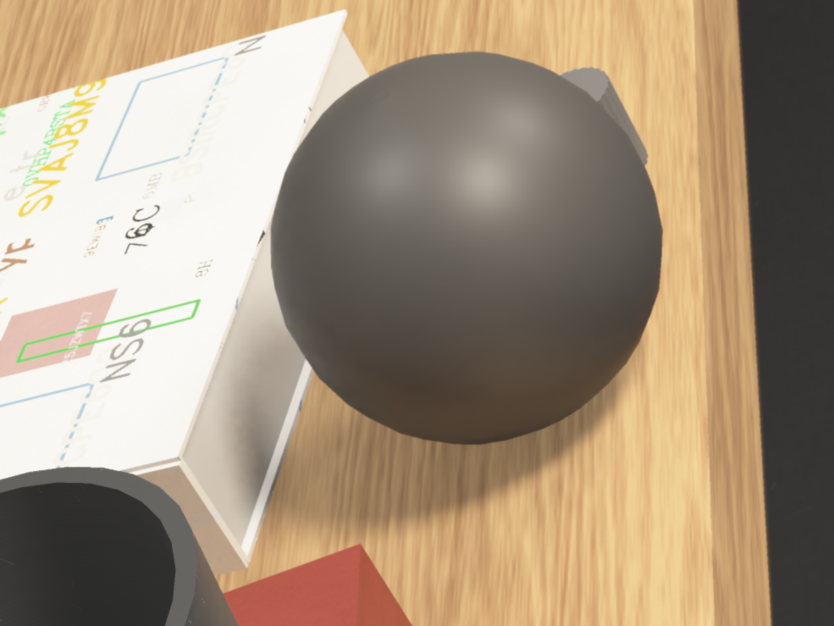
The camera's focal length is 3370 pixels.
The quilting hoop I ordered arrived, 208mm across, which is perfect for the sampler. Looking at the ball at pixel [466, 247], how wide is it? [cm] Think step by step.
Depth ~ 56.3 cm
Opposite edges: (327, 386), (604, 109)
Size in the image = sqrt((604 - 327)**2 + (386 - 109)**2) = 392 px
True size = depth * size in the image / focal length = 56.3 * 392 / 3370 = 6.5 cm
